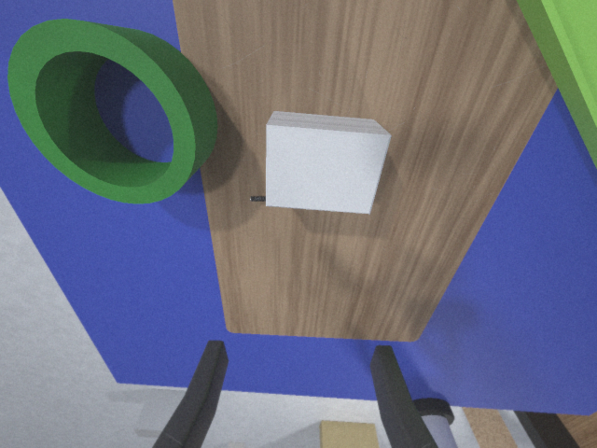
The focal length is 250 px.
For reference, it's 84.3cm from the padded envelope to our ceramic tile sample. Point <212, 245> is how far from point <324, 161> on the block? 15.9cm
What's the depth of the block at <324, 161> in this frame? 15.9cm
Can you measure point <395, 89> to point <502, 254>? 20.7cm
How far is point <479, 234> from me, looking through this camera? 24.7cm
